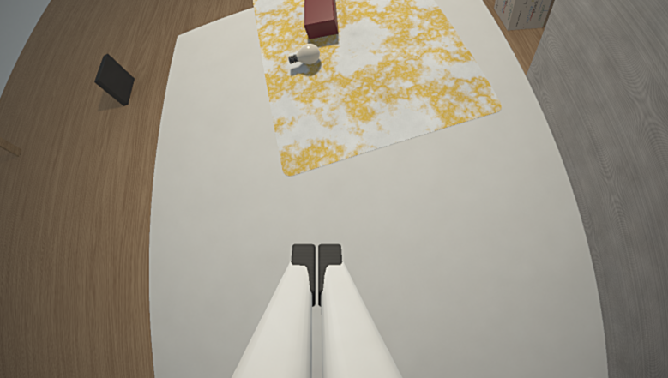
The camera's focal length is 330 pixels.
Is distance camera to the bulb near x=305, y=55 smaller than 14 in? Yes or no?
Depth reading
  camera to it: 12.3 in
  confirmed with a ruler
Yes

